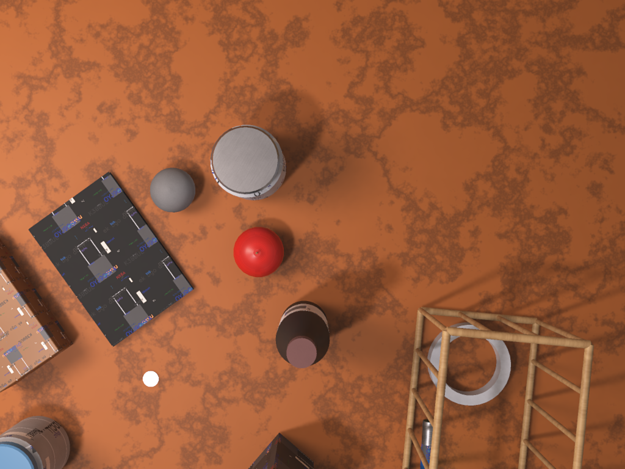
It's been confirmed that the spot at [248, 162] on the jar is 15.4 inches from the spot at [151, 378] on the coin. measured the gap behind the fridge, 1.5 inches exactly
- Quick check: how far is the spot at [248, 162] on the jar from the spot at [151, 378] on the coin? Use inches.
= 15.4
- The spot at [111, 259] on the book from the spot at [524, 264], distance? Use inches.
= 24.8
